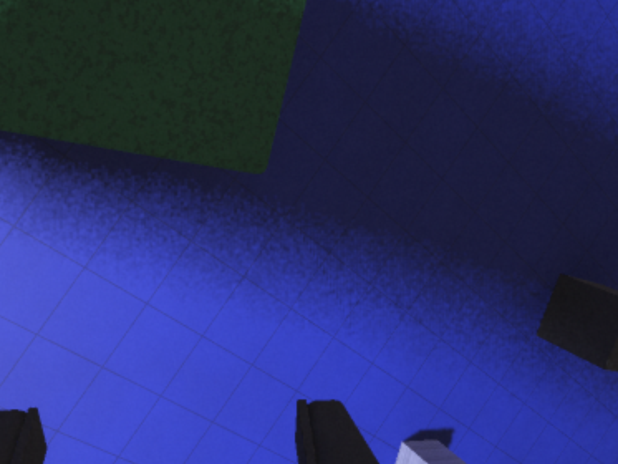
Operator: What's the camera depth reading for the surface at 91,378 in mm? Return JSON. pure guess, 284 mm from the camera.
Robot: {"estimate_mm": 247}
